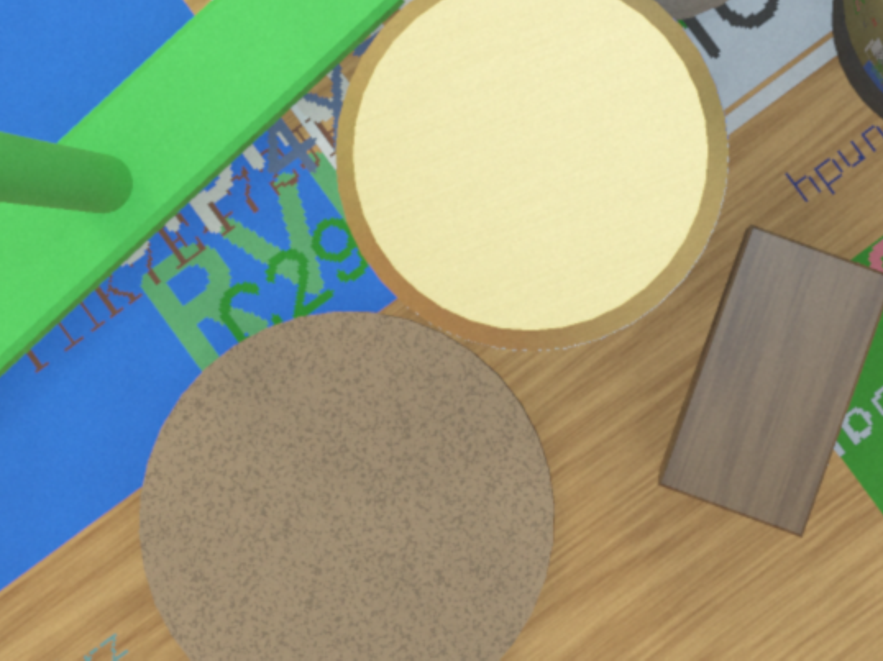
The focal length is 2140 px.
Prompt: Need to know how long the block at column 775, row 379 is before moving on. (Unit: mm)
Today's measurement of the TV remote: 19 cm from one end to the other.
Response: 59 millimetres

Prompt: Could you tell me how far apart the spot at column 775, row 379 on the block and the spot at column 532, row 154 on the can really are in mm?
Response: 93 millimetres

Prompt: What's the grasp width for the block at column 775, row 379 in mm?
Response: 33 millimetres

